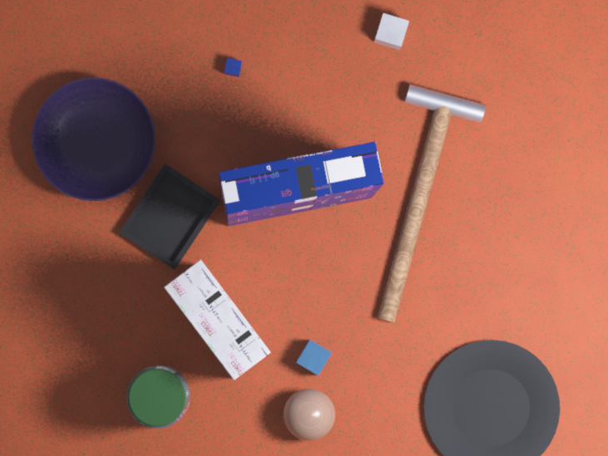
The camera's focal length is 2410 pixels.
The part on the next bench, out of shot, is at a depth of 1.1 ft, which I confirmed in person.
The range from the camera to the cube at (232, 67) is 11 ft.
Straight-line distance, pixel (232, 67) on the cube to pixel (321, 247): 1 ft.
